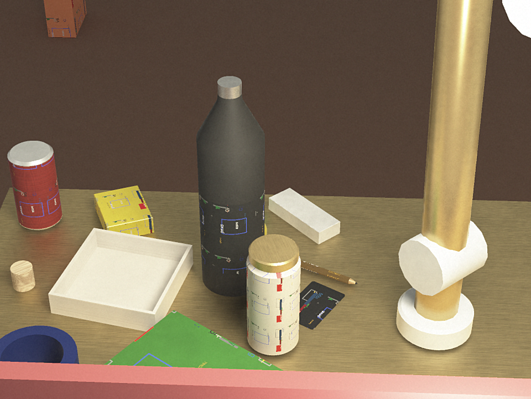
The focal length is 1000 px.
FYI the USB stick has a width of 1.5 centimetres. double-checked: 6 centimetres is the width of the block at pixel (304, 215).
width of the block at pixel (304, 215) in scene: 6 centimetres
